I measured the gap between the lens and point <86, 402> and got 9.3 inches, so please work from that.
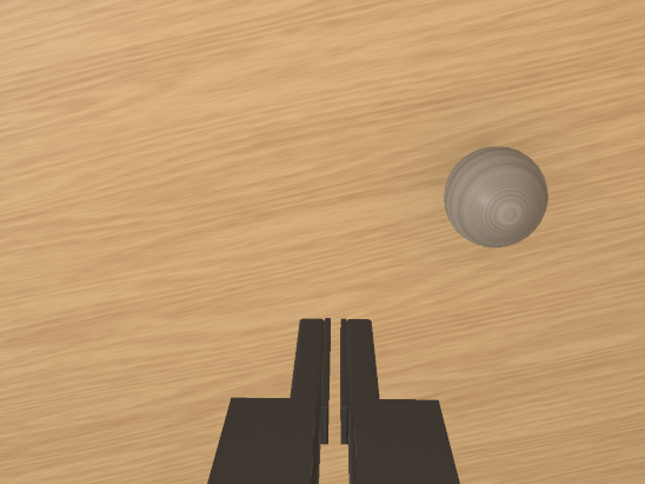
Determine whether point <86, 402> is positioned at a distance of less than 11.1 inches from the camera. Yes
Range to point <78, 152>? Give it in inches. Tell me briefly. Point <78, 152> is at a depth of 7.9 inches.
